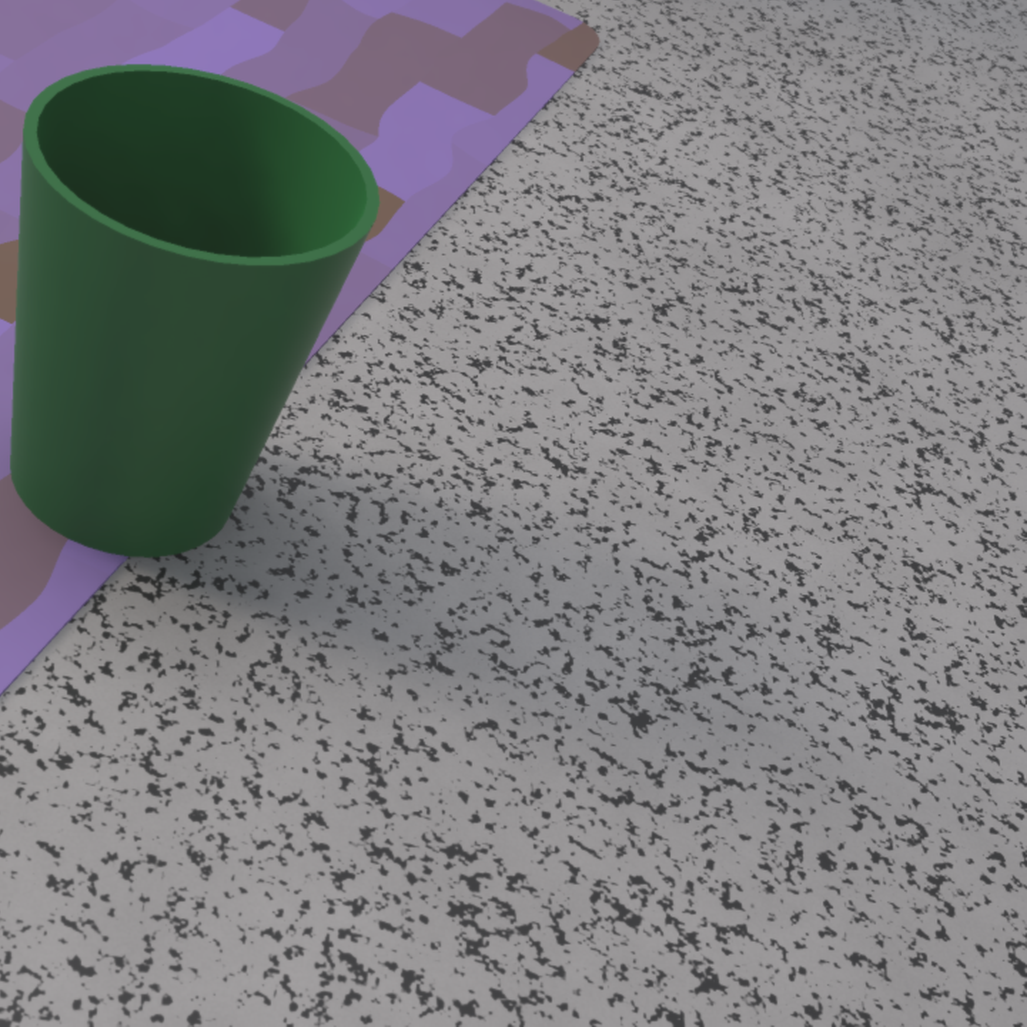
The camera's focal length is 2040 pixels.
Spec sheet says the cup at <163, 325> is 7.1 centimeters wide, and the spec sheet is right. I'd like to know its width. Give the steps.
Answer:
True size ≈ 7.1 cm, as given
There's nothing to calculate: the width is 7.1 cm.
